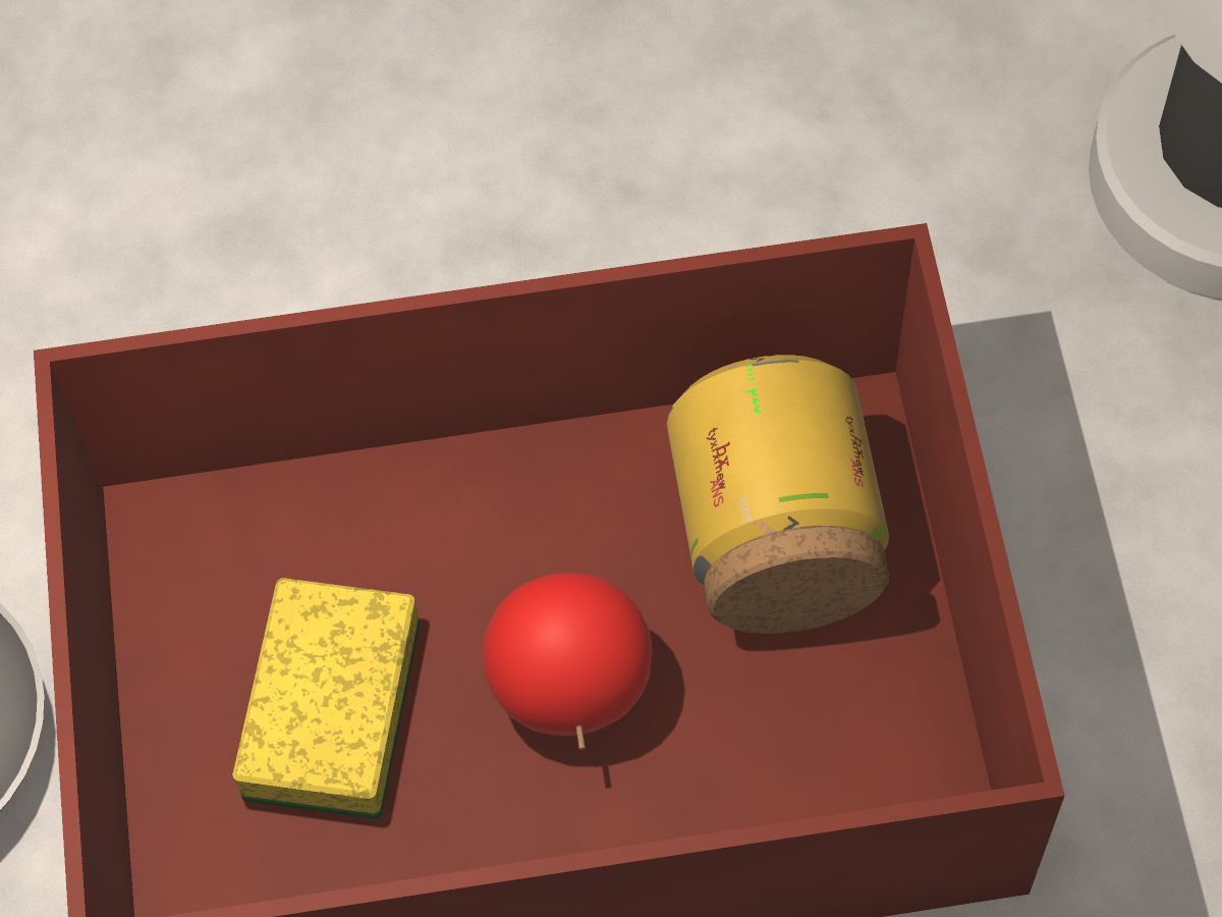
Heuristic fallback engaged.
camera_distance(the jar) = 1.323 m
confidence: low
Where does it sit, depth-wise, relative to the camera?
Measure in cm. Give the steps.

True span ≈ 8.3 cm
Endpoints: (682, 511), (874, 476)
Span in pixels = sqrt((874 - 682)^2 + (511 - 476)^2) = 195 px
Focal length ≈ 2710 px
Distance = focal length * true span / span in pixels = 2710 * 8.3 / 195 = 115.3 cm
